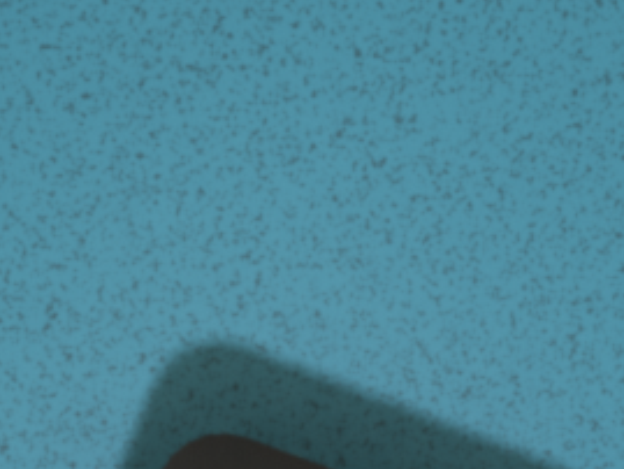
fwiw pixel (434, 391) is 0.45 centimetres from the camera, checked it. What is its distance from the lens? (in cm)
0.45 centimetres can't be right. It looks like about 27.4 centimetres.

